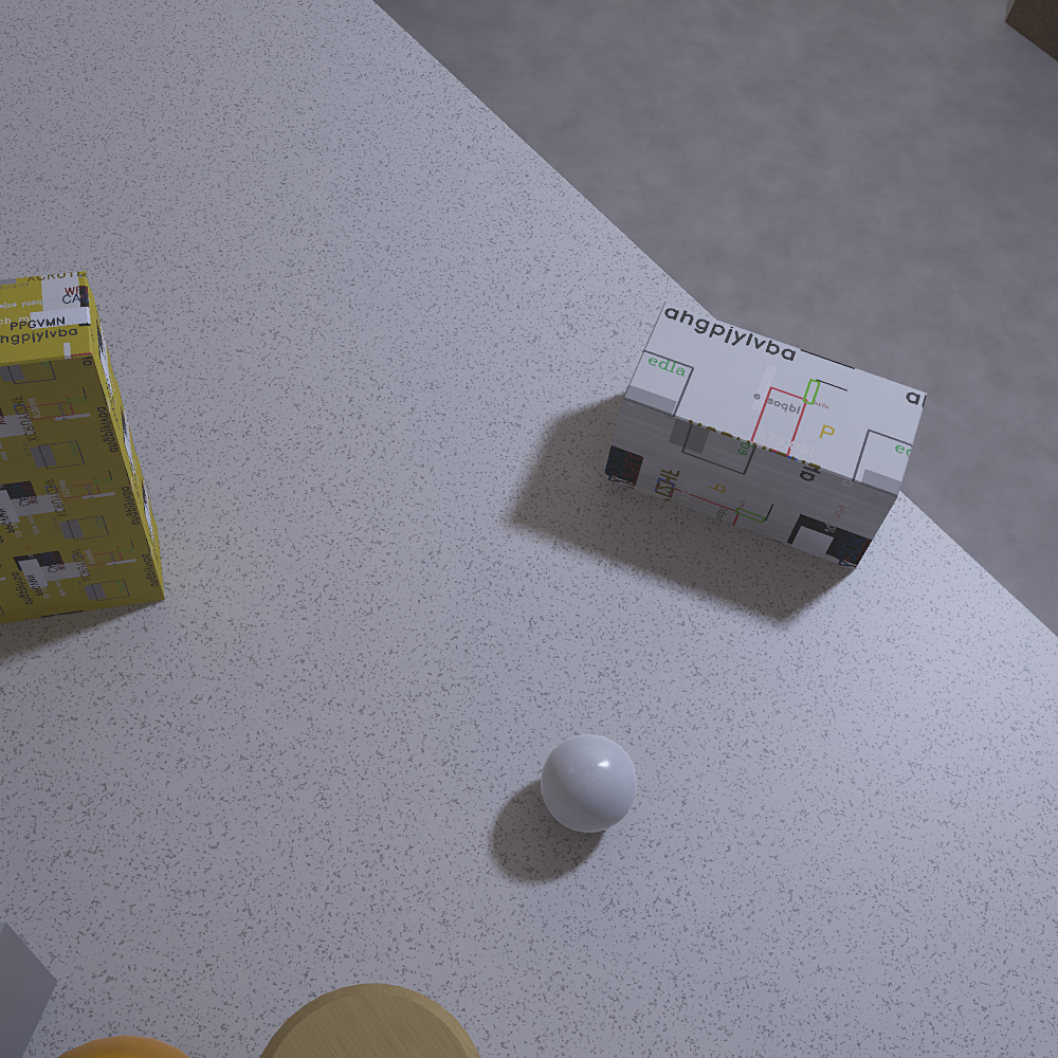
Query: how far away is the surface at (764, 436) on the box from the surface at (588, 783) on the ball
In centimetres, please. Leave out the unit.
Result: 17.4
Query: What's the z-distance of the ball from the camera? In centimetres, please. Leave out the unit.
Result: 55.5
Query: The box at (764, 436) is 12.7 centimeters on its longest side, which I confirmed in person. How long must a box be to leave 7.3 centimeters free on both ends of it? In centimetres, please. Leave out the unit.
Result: 27.3
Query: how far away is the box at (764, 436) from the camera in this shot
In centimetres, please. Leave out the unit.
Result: 61.4
